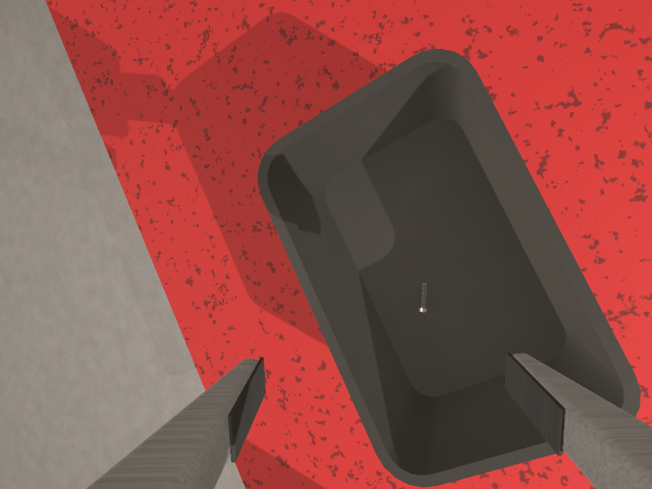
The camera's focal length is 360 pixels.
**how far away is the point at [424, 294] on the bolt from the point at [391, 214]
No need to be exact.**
roughly 2 inches

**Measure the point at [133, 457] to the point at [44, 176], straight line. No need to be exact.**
The distance is about 82 inches.

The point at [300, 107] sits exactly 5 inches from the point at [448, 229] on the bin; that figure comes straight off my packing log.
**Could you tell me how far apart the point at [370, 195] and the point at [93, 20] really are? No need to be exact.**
I get 11 inches.

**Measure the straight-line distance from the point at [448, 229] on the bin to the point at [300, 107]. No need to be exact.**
5 inches

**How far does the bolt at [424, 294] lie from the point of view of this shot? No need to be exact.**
The camera is 8 inches from the bolt at [424, 294].

